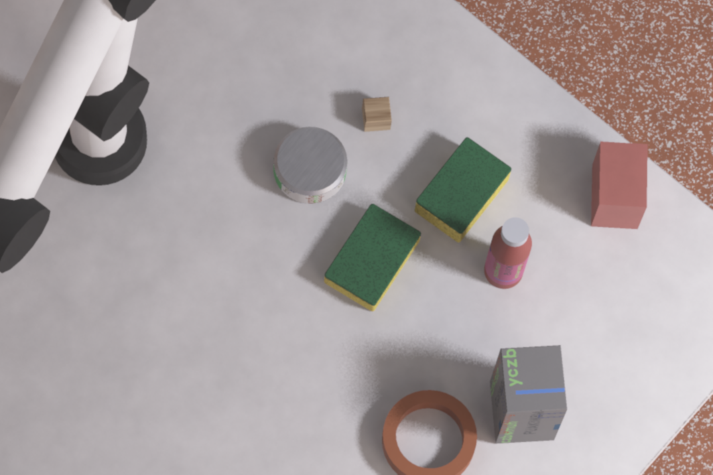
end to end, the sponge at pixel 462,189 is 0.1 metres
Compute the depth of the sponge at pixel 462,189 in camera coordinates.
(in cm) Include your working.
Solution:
Physical size ≈ 10.0 cm (from the question)
Endpoints: (434, 225), (491, 153)
Size in the image = √((491 - 434)² + (225 - 153)²) = 92 px
Focal length ≈ 2810 px
Depth = focal length × physical size / size in the image = 2810 × 10.0 / 92 = 305.4 cm
